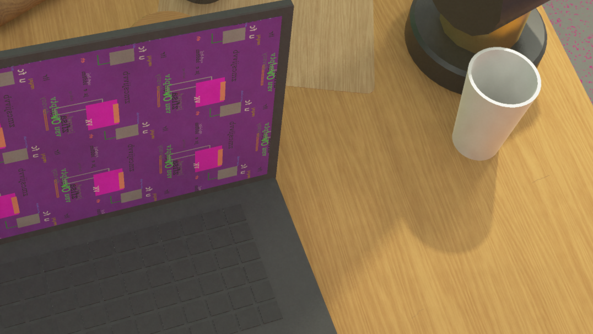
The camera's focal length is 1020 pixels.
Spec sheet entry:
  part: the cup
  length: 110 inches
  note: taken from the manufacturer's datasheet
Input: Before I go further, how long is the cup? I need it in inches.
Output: 110 inches can't be right. It looks like about 4.3 inches.
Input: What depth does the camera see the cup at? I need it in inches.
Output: 35.6 inches
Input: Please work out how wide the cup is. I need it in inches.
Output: 2.3 inches
